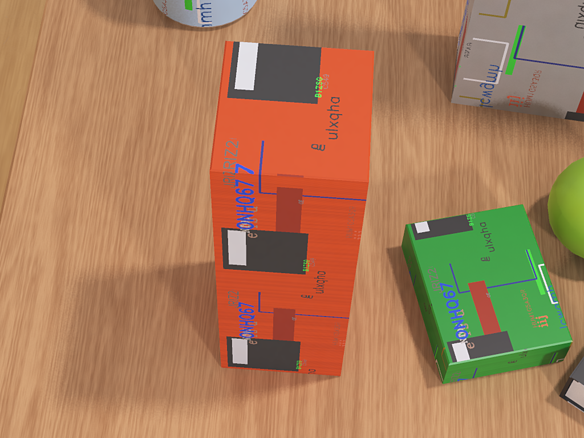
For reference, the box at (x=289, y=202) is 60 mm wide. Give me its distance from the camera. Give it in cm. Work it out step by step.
Physical size = 6.0 cm, as given
Edge pixels: (211, 203), (364, 214)
Size in pixels = sqrt((364 - 211)^2 + (214 - 203)^2) = 153 px
Focal length ≈ 1230 px
Distance = focal length * physical size / size in pixels = 1230 * 6.0 / 153 = 48.2 cm
